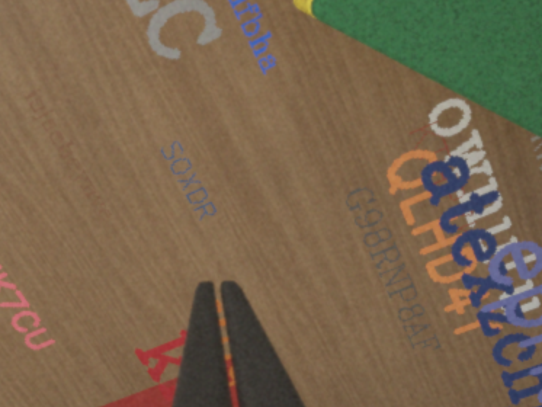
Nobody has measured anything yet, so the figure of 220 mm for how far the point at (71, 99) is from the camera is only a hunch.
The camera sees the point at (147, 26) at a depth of 148 mm.
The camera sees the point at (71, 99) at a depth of 152 mm.
